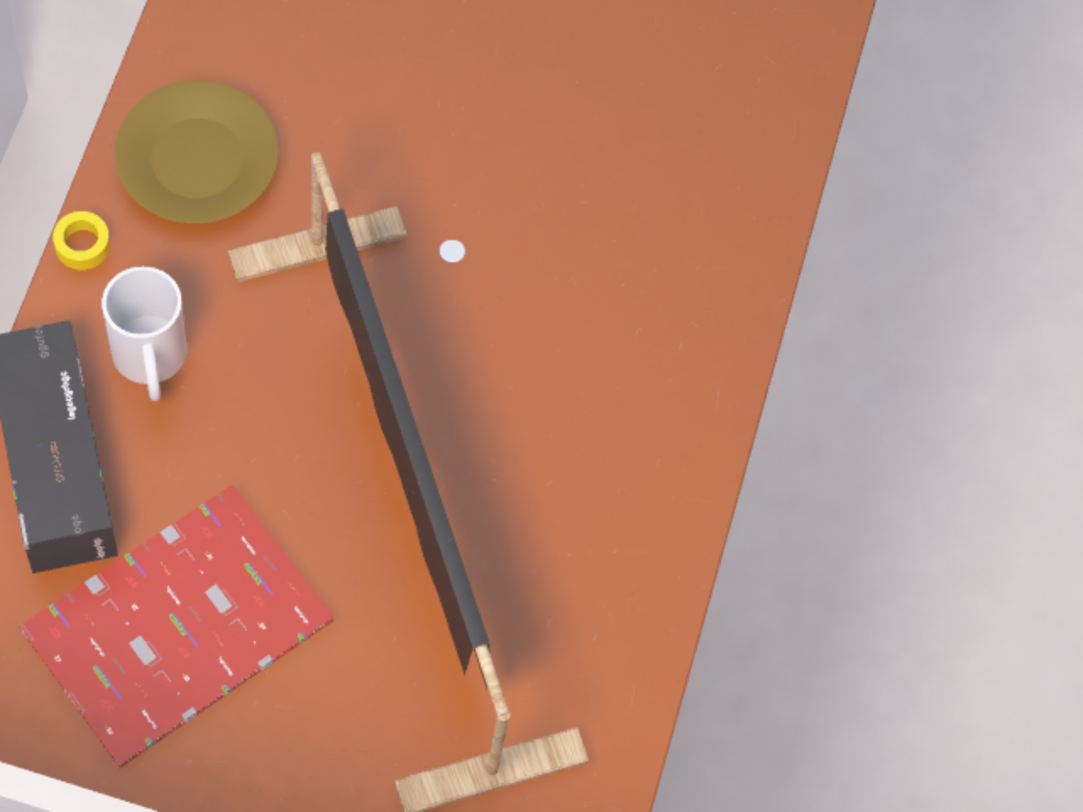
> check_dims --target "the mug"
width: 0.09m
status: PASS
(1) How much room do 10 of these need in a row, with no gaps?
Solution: 0.9m.
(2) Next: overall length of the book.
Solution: 0.3m.
